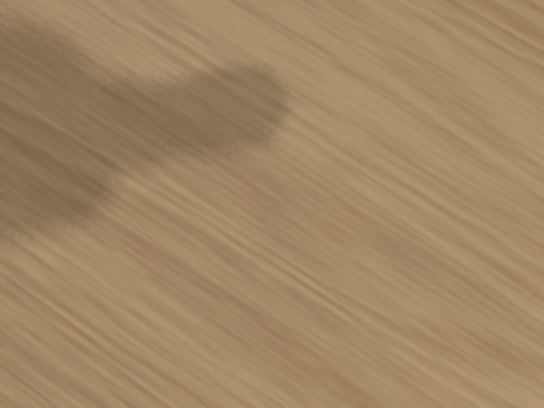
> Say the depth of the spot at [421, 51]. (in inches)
12 inches
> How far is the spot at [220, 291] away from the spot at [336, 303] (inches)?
1.5 inches
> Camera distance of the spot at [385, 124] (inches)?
11.9 inches
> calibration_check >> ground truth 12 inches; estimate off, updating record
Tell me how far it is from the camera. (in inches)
12 inches
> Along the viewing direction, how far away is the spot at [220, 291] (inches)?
12 inches
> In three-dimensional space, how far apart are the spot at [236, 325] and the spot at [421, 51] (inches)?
4.2 inches
